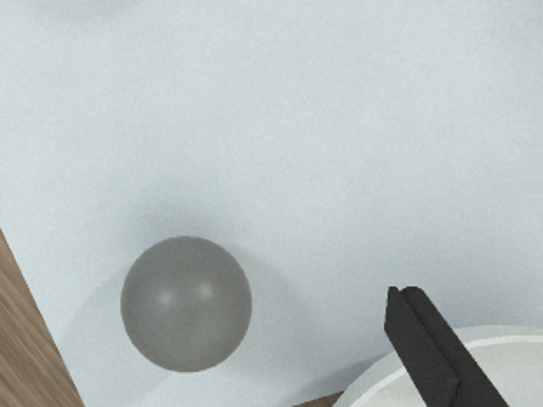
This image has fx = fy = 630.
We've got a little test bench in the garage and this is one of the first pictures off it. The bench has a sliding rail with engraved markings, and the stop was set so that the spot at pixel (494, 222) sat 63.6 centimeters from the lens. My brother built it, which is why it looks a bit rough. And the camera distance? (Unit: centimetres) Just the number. 63.6
